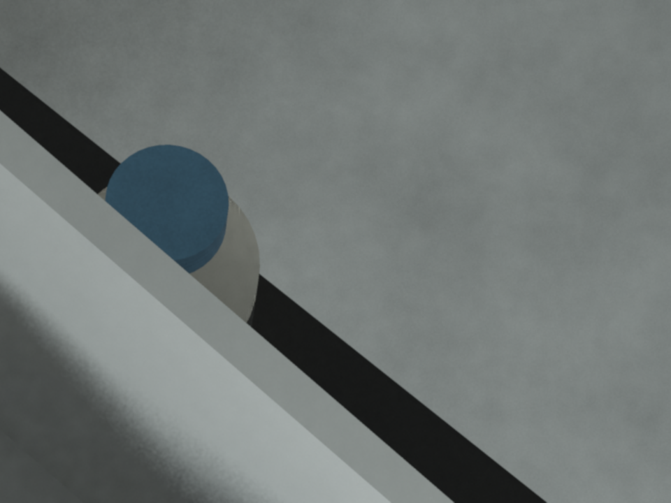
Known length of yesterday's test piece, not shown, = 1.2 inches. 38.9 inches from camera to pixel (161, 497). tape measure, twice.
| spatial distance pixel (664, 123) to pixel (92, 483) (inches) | 40.3 |
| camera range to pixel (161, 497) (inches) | 38.9 |
